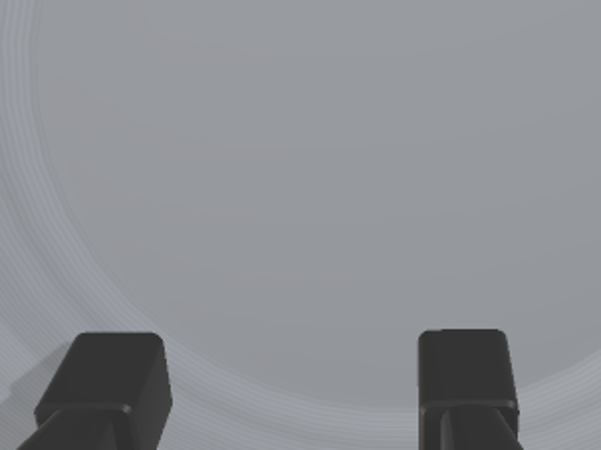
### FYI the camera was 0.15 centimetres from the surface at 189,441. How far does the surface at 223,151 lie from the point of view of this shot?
18.2 centimetres

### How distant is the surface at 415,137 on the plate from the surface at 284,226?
3.2 centimetres

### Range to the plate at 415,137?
17.5 centimetres

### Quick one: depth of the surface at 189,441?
I think there's been a mix-up: it looks like 20.9 centimetres, not 0.15 centimetres.

